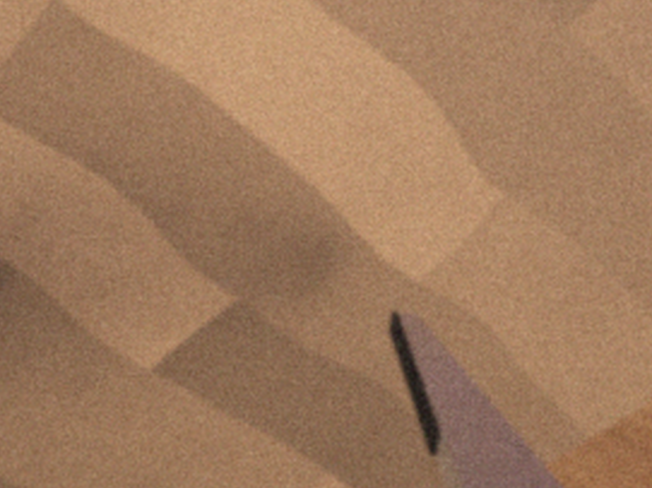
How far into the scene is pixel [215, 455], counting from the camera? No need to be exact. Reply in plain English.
It's roughly 23 cm from the lens.
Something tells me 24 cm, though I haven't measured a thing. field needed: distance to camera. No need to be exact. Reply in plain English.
Maybe 23 cm.
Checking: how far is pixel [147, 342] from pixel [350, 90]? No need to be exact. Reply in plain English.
Somewhere around 8 cm.
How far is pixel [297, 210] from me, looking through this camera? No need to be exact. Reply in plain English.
It's about 18 cm away.
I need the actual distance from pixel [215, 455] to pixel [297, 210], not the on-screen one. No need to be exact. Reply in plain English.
Estimated: 8 cm.
